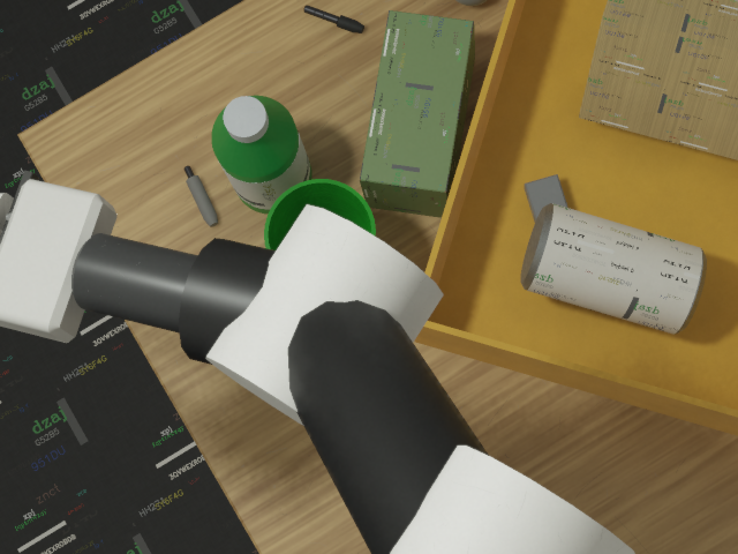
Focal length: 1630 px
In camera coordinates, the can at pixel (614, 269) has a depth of 1158 millimetres.
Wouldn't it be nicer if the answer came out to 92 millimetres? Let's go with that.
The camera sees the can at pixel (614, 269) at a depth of 1158 millimetres.
